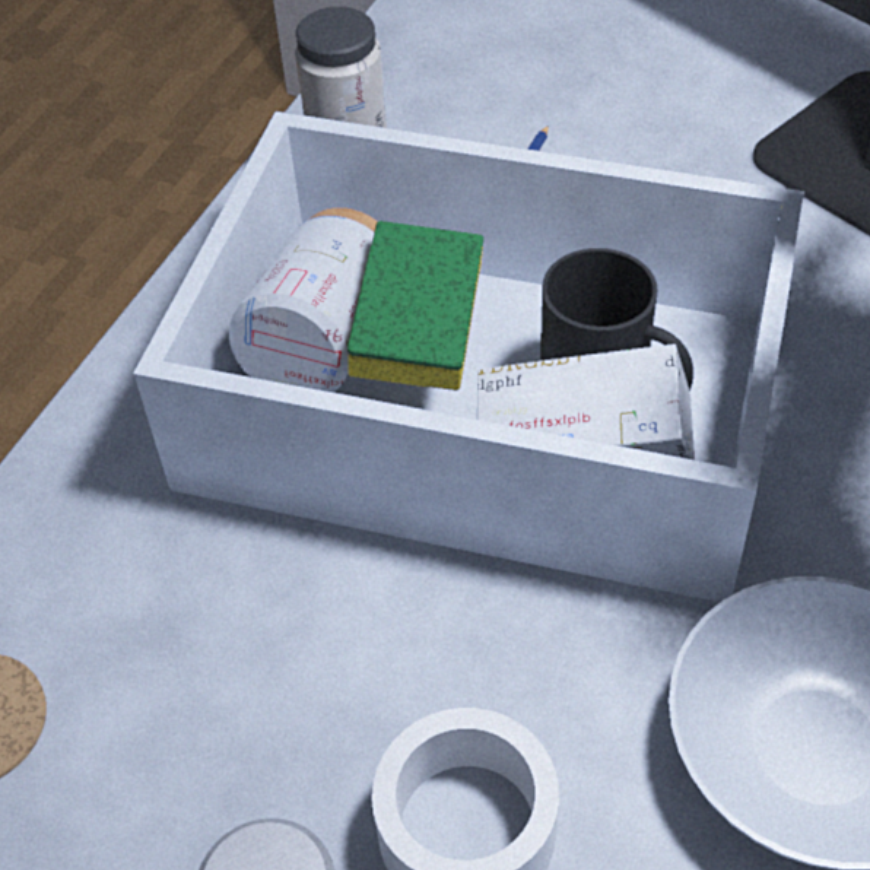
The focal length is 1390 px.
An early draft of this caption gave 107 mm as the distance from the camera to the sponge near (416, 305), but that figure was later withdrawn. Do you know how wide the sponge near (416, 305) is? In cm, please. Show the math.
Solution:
Depth ≈ 89.5 cm
Edges: (359, 295), (471, 314)
Span in pixels = sqrt((471 - 359)^2 + (314 - 295)^2) = 114 px
Physical span = depth * span in pixels / focal length = 89.5 * 114 / 1390 = 7.3 cm
